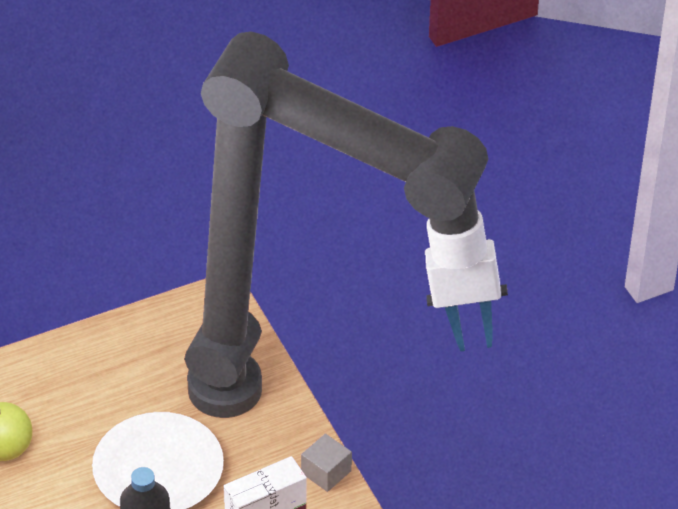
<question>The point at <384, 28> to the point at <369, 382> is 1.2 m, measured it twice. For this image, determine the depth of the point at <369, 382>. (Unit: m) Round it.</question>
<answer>5.4 m</answer>
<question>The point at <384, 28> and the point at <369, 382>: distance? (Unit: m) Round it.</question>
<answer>1.2 m</answer>
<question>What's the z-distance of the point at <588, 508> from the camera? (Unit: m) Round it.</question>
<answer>5.1 m</answer>
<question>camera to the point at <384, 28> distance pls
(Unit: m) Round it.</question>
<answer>6.2 m</answer>
